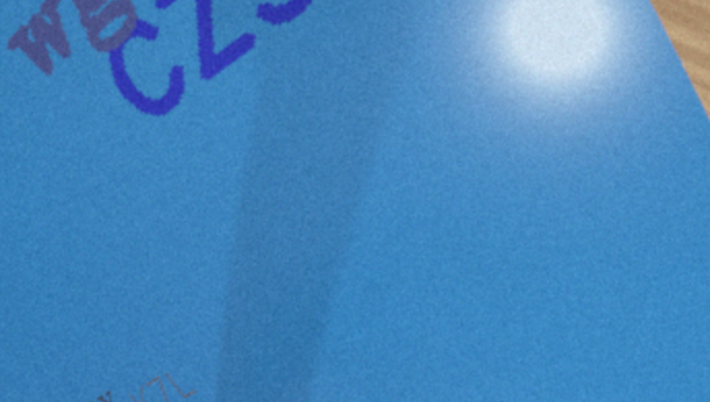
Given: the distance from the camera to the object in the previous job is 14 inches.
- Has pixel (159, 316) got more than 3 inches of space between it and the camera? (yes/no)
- yes
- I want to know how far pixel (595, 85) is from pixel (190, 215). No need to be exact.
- 2 inches
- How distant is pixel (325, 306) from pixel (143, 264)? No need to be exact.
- 1 inch
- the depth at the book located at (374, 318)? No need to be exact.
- 4 inches
